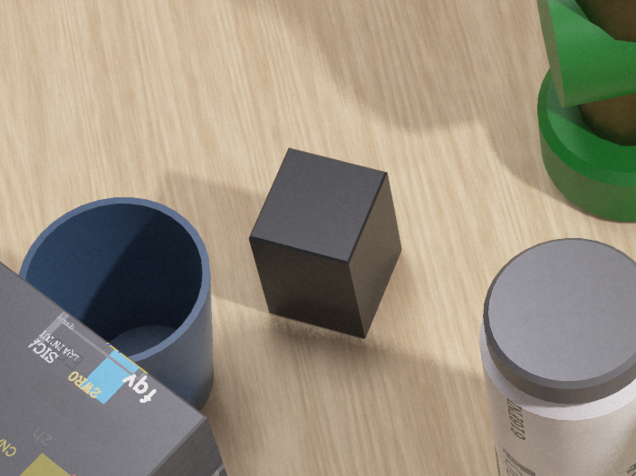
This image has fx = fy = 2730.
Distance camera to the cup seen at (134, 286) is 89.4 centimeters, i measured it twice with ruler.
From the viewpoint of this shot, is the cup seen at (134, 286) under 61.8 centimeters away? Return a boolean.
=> false
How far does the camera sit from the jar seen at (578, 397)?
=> It's 75.9 centimeters away.
